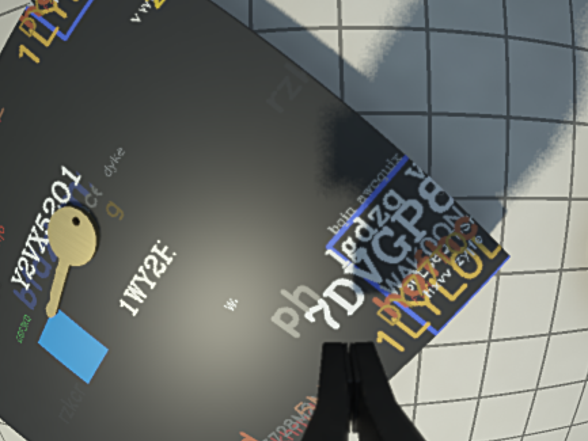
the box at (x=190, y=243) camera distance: 16 cm.
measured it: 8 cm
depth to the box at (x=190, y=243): 8 cm.
